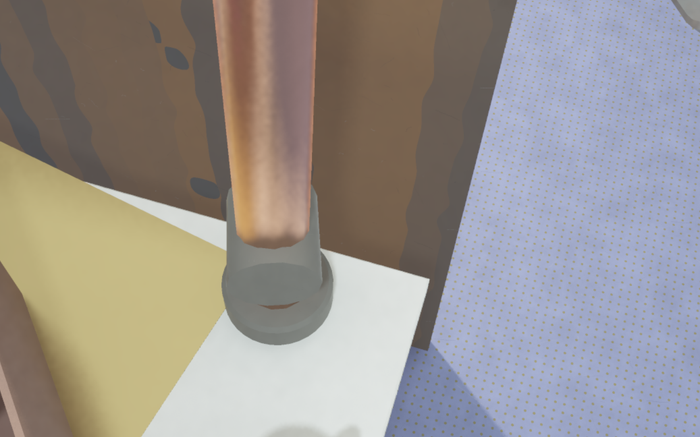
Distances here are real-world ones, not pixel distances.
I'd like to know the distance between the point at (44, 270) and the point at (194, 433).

Just about 22.2 centimetres.

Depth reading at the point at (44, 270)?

About 84.9 centimetres from the camera.

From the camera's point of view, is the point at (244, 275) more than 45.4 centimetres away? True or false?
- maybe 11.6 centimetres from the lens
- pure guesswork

true

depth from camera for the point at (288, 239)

Around 69.4 centimetres.

